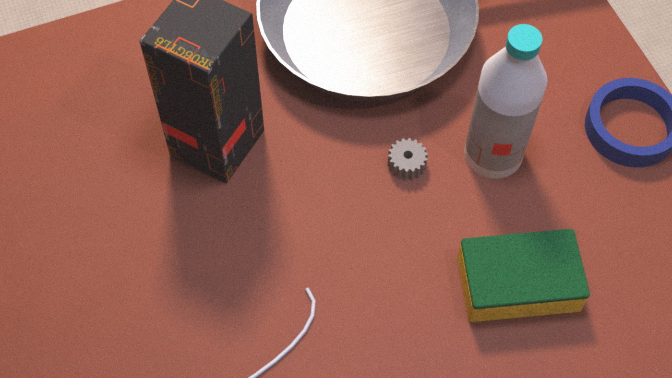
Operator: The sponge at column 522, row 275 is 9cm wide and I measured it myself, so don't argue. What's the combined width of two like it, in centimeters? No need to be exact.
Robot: 18
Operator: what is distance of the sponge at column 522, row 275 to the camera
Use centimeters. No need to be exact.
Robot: 106
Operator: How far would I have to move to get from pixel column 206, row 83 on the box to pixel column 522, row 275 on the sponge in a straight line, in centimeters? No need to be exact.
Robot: 39
